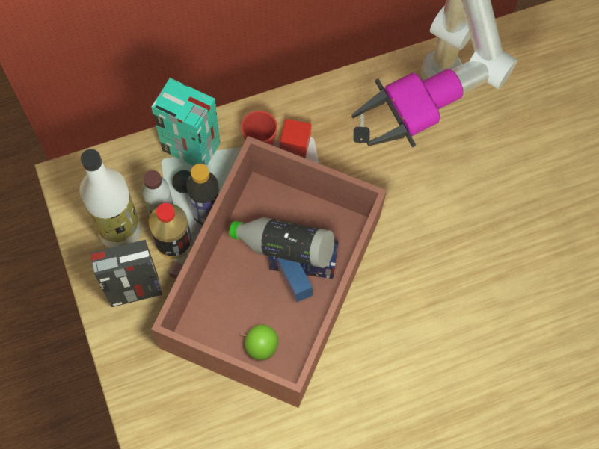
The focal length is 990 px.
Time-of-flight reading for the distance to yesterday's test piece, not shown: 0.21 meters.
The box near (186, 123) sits 1.67 meters from the camera.
